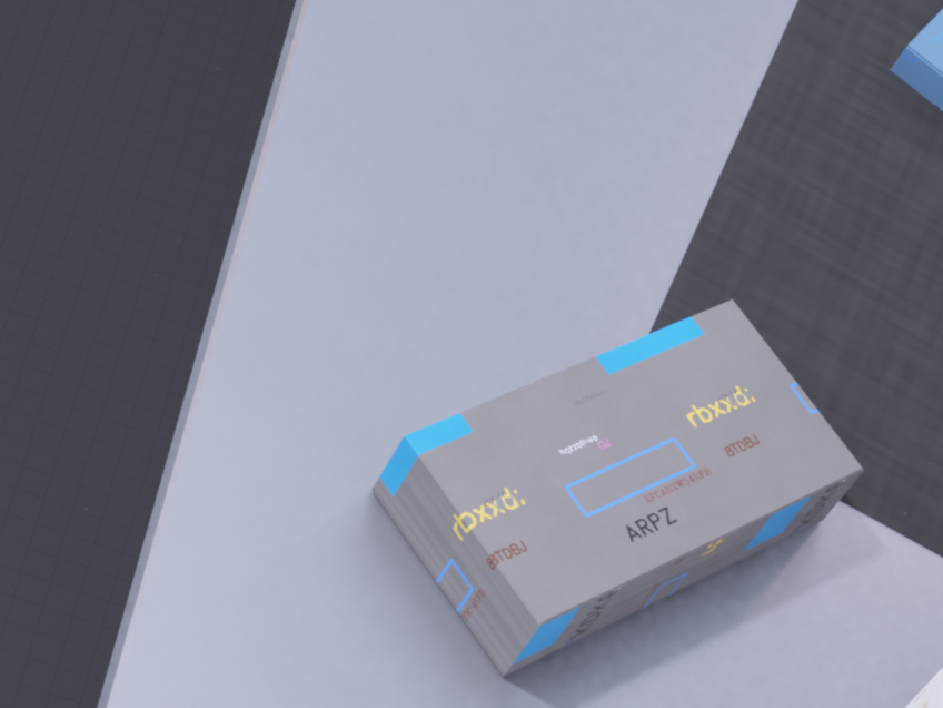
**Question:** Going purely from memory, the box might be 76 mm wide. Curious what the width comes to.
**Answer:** 92 mm.

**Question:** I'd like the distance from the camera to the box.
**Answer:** 1126 mm.

